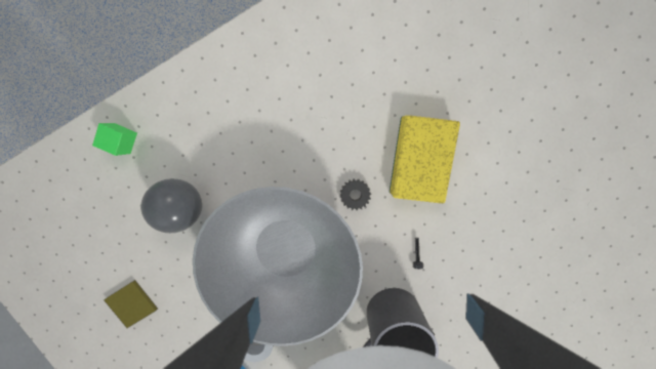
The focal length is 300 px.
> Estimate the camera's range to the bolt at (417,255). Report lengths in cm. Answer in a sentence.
The camera is separated from the bolt at (417,255) by 39.8 cm.
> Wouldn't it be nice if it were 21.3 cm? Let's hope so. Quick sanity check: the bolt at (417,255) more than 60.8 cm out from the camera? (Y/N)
N.
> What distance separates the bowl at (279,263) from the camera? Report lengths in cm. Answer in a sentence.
In camera coordinates, the bowl at (279,263) has a depth of 41 cm.
